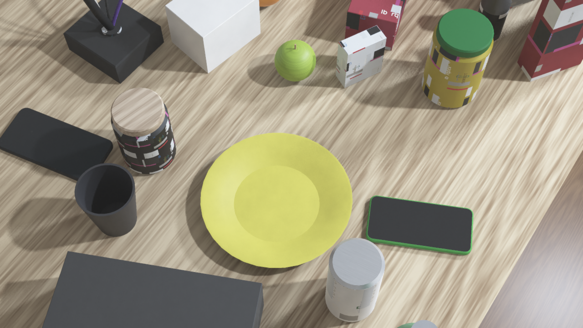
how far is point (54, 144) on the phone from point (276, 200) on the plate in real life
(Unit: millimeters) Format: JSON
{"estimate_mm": 331}
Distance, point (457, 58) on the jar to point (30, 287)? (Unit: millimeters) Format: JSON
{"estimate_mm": 645}
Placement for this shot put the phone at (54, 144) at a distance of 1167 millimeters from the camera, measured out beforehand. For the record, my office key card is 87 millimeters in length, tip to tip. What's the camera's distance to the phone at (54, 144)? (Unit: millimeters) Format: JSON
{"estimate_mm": 1167}
